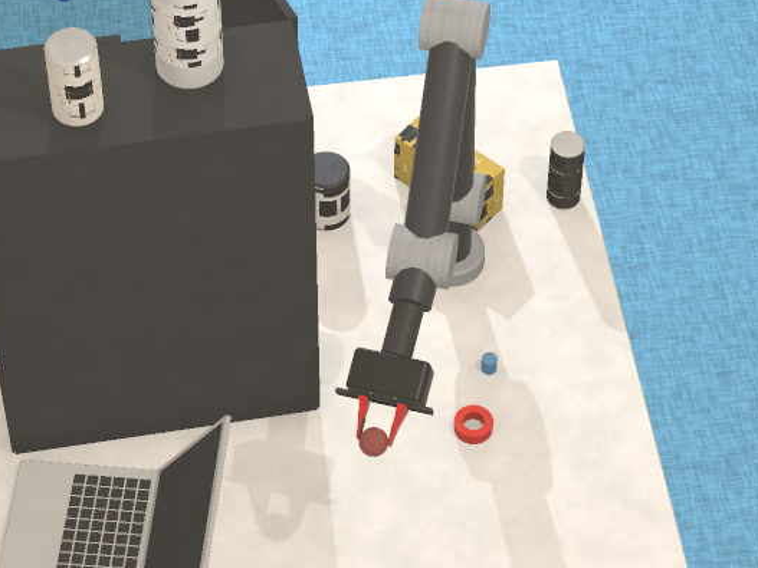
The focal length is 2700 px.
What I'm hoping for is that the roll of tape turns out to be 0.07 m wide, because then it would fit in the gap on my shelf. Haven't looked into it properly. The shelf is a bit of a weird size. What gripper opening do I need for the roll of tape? ~0.05 m
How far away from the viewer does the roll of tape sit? ~3.93 m
